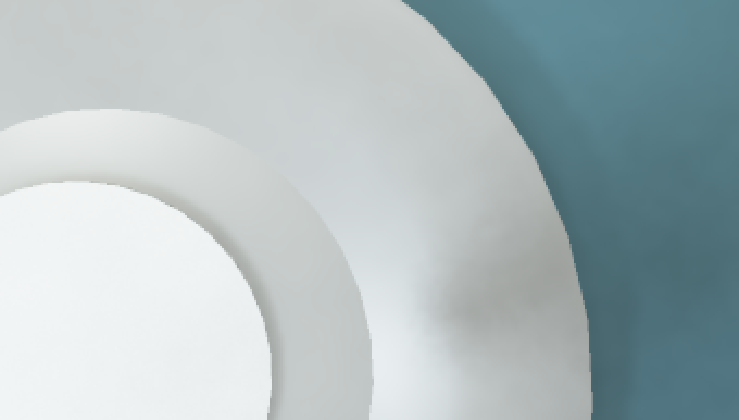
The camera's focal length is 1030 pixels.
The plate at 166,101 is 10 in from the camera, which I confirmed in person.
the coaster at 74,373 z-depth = 10 in
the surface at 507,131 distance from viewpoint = 9.7 in
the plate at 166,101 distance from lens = 10 in
